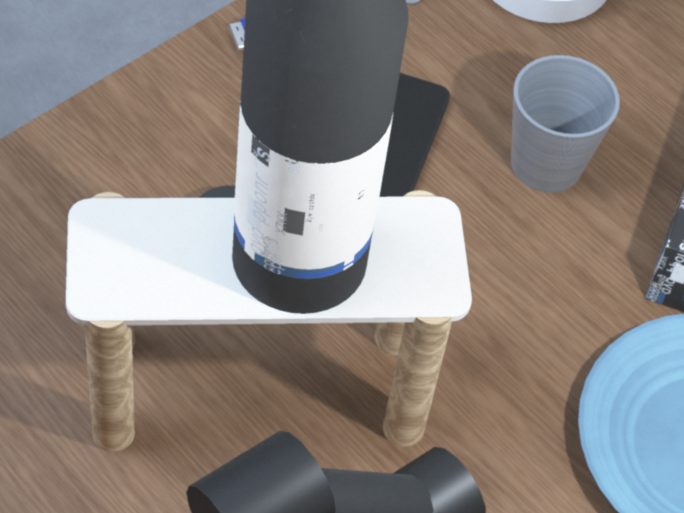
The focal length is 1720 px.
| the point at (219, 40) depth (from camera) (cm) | 143.5 |
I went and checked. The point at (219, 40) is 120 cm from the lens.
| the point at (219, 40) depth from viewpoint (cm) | 120 |
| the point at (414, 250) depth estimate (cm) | 94.3 |
